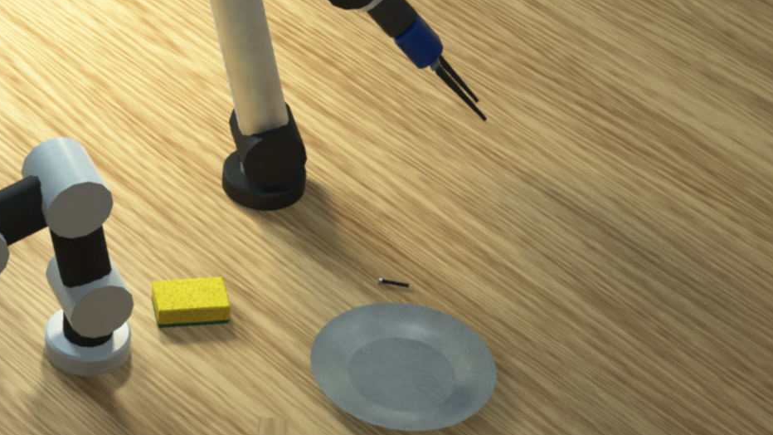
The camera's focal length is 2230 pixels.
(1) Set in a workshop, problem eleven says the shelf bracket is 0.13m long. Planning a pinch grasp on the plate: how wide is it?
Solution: The plate measures 0.27m across.
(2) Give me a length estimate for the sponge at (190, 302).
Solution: The longest visible dimension of the sponge at (190, 302) is 0.11m.
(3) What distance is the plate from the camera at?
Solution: The camera sees the plate at a depth of 3.22m.
